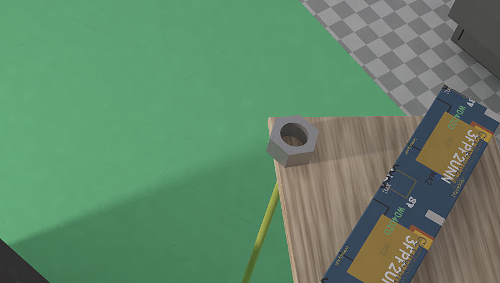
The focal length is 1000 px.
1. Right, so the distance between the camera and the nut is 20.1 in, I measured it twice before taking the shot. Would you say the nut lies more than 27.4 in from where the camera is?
No.
